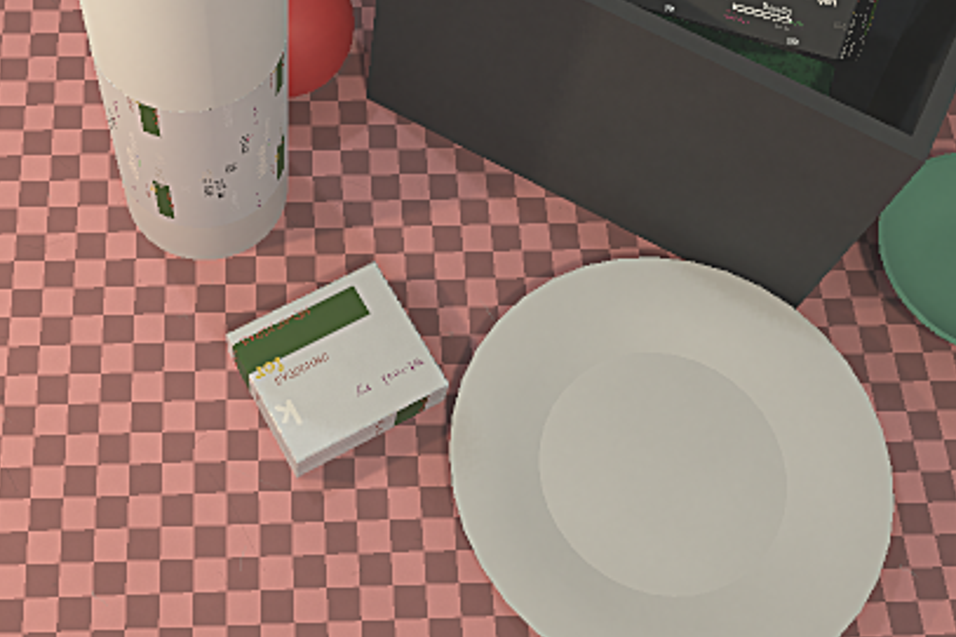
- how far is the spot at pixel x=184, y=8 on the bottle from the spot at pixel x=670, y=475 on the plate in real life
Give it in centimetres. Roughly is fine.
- 35 centimeters
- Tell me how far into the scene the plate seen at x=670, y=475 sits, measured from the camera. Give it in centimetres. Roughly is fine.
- 68 centimeters
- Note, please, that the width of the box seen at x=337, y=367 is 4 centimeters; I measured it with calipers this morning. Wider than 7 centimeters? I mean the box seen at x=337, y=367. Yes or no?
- No
